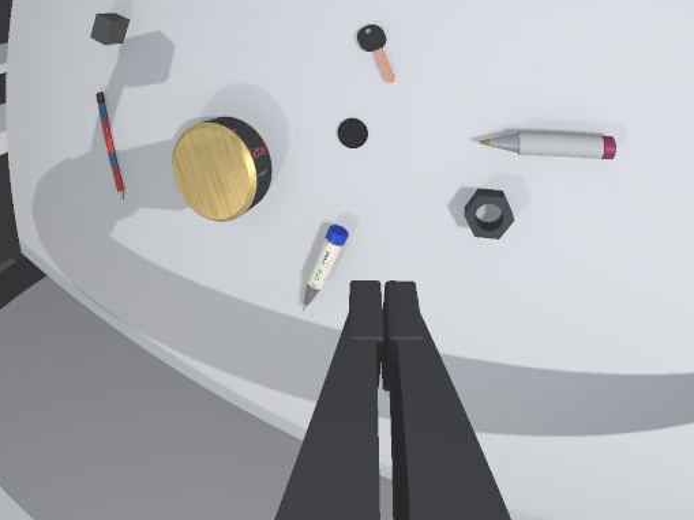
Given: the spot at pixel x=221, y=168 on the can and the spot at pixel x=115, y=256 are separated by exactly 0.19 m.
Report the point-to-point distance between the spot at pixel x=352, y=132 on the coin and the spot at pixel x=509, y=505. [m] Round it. 0.4 m
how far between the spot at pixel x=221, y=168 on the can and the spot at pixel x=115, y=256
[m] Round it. 0.19 m
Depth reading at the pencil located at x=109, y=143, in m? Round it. 0.25 m
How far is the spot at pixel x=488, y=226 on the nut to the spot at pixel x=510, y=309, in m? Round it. 0.06 m
